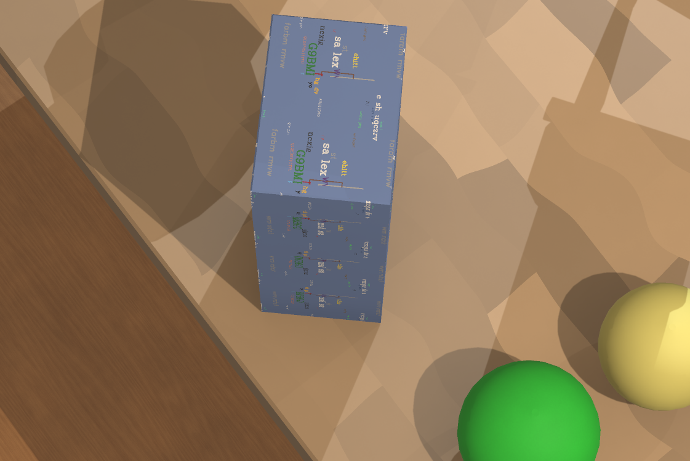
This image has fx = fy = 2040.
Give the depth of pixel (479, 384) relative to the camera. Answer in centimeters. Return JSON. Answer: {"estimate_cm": 103.8}
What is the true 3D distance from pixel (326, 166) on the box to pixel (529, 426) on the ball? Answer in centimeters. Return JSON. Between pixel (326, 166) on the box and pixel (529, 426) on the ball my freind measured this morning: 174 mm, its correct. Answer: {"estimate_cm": 17.4}
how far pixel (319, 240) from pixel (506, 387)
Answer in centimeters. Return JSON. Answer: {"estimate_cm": 12.3}
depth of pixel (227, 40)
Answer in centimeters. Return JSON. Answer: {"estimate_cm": 116.4}
